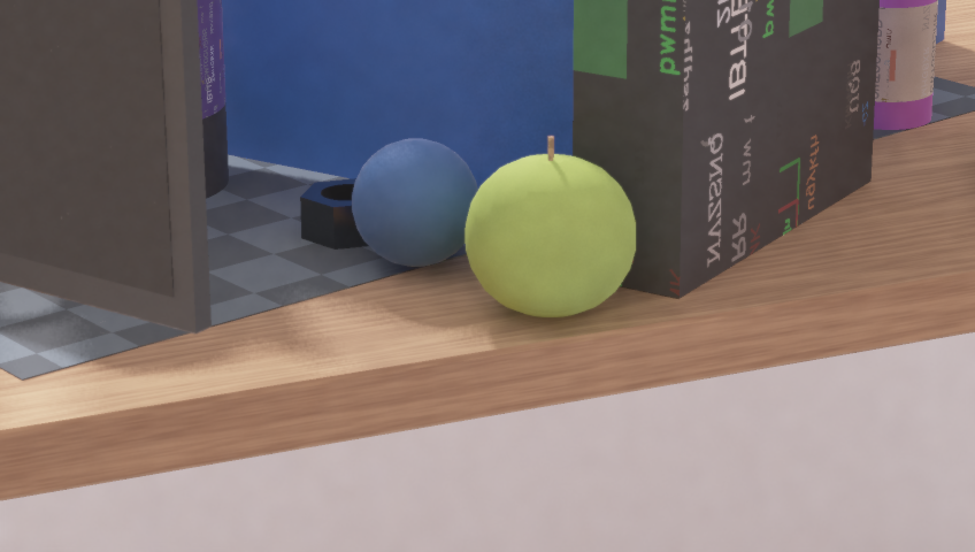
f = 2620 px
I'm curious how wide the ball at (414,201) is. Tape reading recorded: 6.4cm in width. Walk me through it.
Physical size = 6.4 cm, as given
Answer: 6.4 cm
